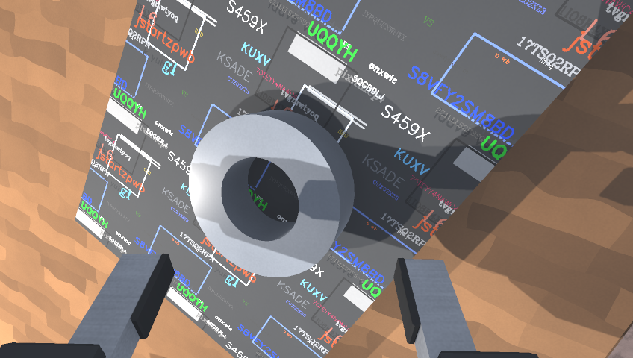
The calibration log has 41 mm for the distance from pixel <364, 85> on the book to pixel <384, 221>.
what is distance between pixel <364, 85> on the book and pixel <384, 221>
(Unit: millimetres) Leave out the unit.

41

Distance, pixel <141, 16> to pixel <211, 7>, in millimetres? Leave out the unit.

29

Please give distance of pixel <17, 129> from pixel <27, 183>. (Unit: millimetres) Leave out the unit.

30

